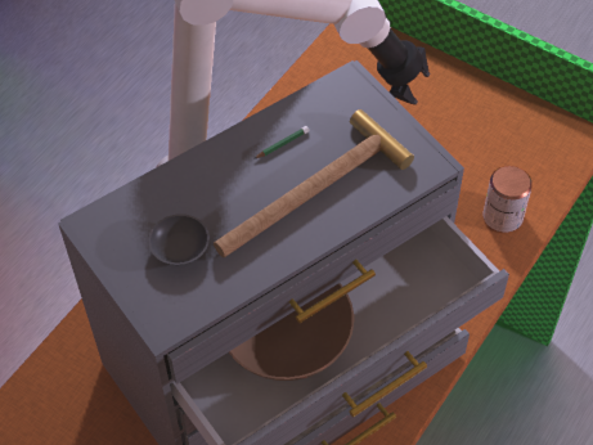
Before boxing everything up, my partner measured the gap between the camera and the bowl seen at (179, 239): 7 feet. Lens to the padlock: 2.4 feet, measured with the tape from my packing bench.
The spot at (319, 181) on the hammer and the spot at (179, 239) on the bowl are 1 foot apart.
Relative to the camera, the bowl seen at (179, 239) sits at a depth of 7 feet.
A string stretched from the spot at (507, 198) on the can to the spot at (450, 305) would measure 2 feet.
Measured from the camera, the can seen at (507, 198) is 9 feet away.
